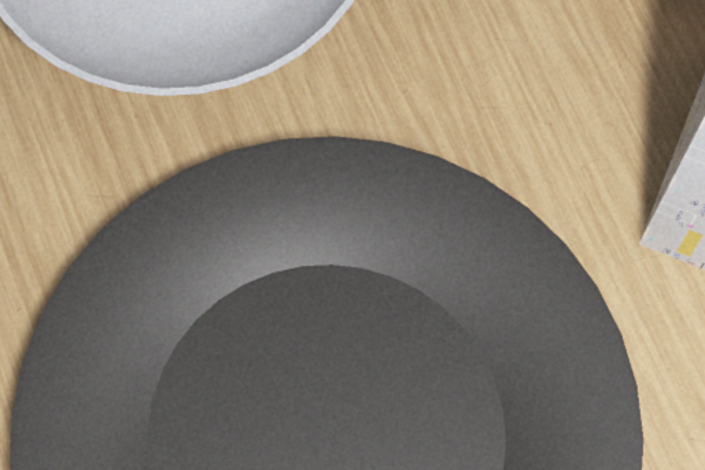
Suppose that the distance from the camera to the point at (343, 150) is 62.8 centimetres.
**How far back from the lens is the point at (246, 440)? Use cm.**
It's 60.2 centimetres away.

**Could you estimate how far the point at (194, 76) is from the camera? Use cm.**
Depth: 63.2 centimetres.

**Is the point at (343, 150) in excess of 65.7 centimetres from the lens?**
No.

